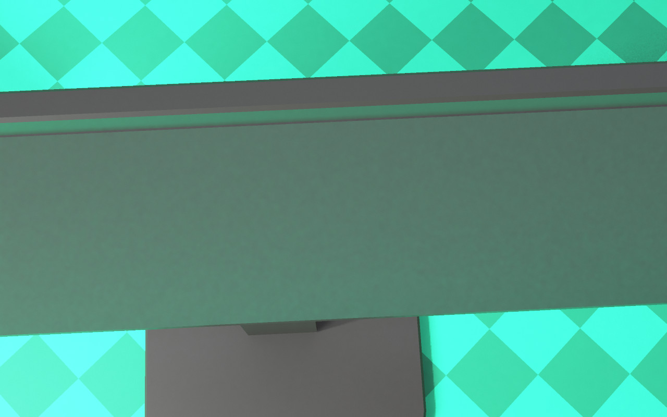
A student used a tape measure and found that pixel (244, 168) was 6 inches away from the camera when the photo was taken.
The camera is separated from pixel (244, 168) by 6 inches.
